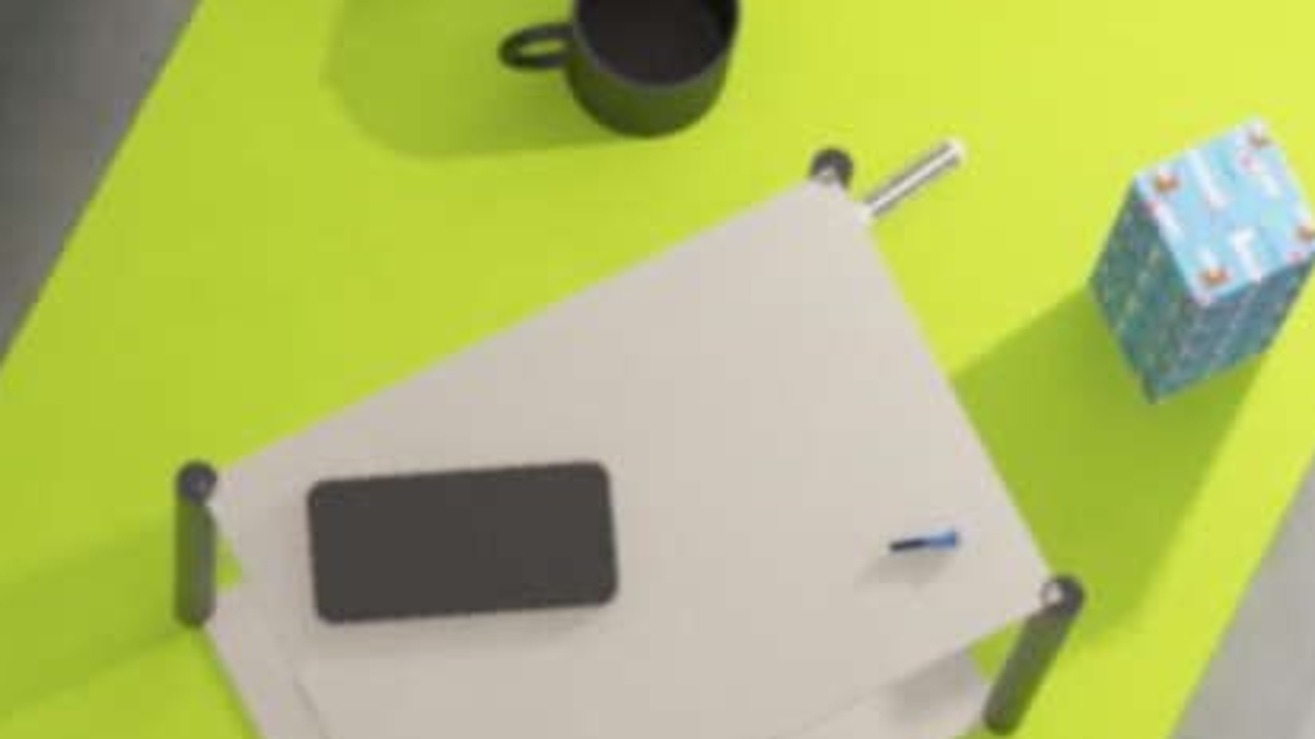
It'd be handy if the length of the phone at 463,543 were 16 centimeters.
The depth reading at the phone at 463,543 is 406 centimeters.
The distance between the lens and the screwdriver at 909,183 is 440 centimeters.
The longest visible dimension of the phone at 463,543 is 14 centimeters.
